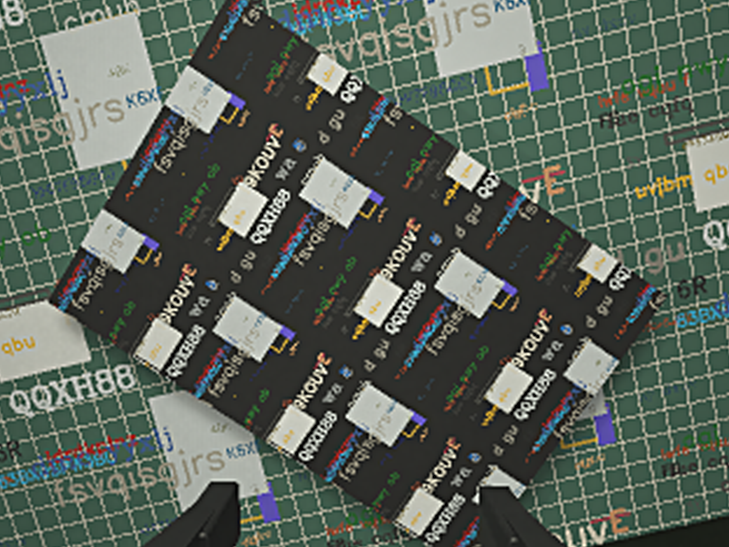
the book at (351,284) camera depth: 22.1 centimeters.
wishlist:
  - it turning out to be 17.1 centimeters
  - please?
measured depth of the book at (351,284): 22.1 centimeters.
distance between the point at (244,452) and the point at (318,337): 7.3 centimeters.
